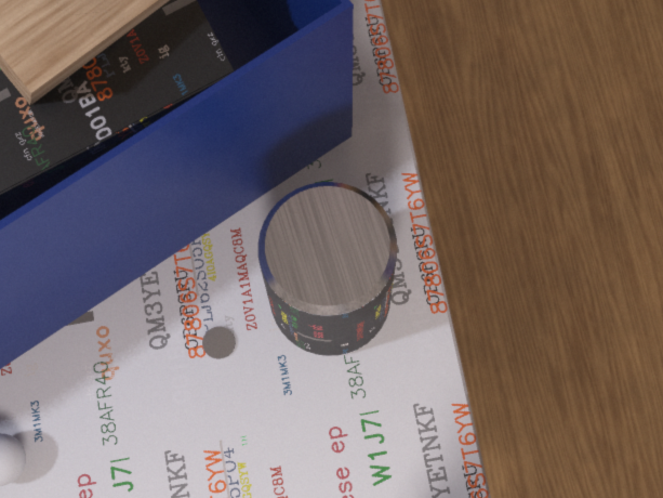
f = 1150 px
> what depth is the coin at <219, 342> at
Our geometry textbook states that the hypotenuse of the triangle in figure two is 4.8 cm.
About 70.1 cm.
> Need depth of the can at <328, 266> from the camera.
About 60.1 cm.
